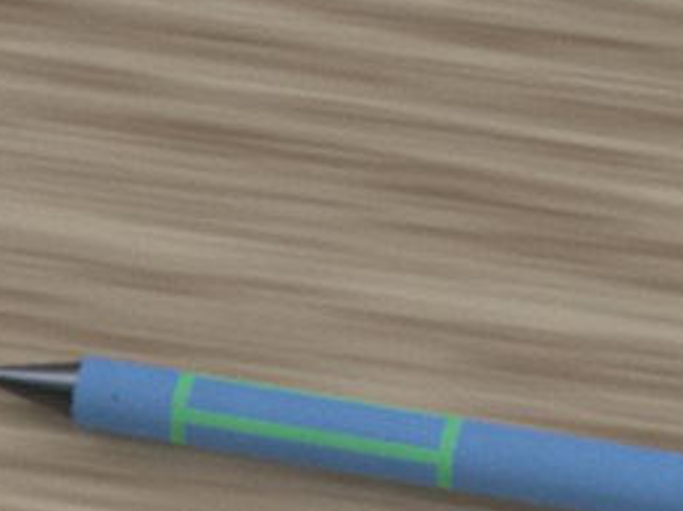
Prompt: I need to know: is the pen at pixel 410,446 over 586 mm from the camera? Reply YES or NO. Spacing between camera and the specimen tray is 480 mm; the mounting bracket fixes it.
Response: YES

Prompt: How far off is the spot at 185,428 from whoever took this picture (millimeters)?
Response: Around 749 mm

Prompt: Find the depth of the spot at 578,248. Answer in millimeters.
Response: Around 776 mm

